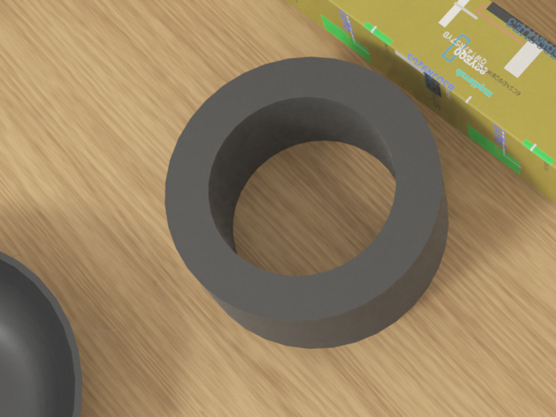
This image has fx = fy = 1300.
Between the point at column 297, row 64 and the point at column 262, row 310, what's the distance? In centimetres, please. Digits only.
10.5
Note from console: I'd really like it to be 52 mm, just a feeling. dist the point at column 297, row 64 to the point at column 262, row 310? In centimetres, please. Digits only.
10.5
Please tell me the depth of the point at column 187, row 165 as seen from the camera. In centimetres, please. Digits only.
53
